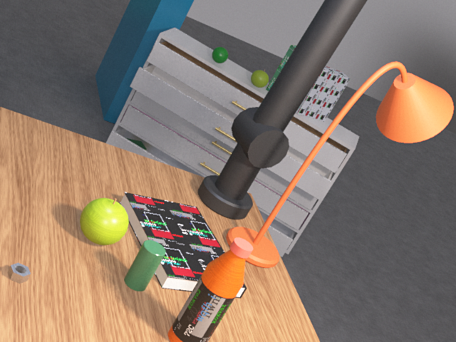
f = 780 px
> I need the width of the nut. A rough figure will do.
3 centimeters
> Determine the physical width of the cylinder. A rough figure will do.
4 centimeters
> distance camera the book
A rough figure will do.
136 centimeters
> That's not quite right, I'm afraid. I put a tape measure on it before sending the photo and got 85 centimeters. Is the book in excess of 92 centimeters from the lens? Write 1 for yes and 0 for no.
0
